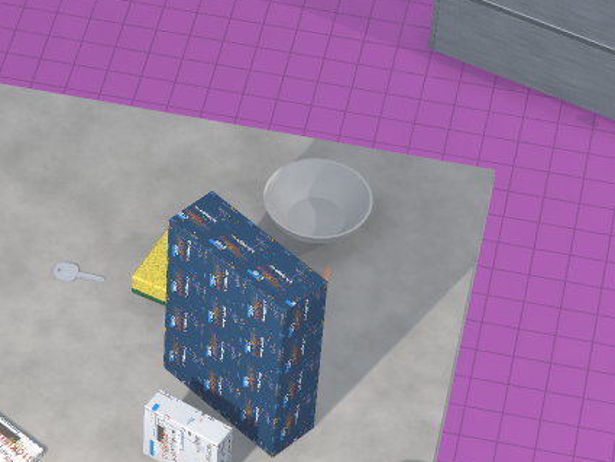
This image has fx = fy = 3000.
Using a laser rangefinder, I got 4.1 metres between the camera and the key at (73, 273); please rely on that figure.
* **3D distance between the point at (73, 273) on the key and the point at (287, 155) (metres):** 0.4
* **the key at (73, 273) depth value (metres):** 4.1
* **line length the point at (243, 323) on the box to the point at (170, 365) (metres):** 0.2
